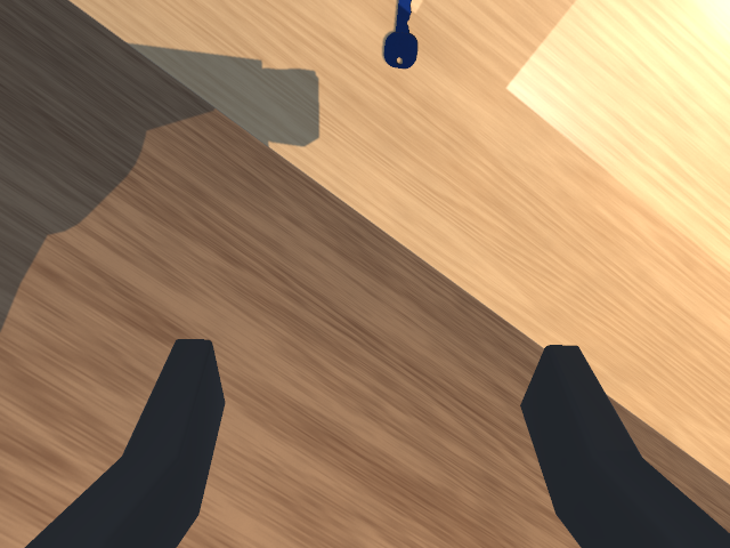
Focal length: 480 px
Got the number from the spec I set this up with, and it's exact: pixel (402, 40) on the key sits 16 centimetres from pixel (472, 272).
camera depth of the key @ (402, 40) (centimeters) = 26.6
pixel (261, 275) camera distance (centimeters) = 35.6
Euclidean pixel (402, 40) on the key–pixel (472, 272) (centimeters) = 16
